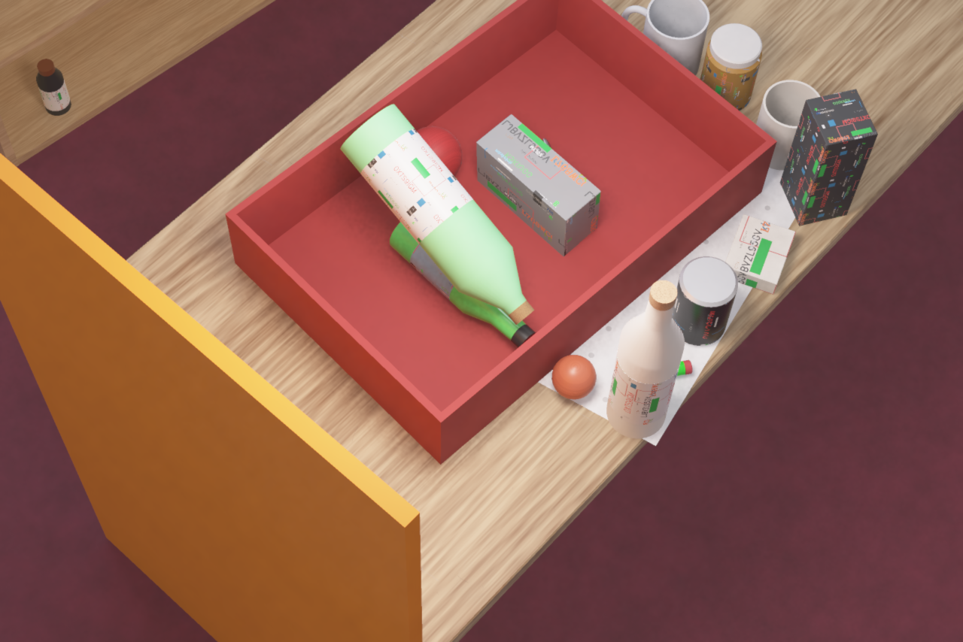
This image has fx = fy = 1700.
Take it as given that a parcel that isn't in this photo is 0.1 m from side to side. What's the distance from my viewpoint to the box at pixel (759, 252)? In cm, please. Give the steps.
Physical size ≈ 7.2 cm
Edges: (732, 244), (784, 263)
Size in pixels = √((784 - 732)² + (263 - 244)²) = 55 px
Distance from the camera = focal length · physical size / size in pixels = 1700 · 7.2 / 55 = 222.5 cm
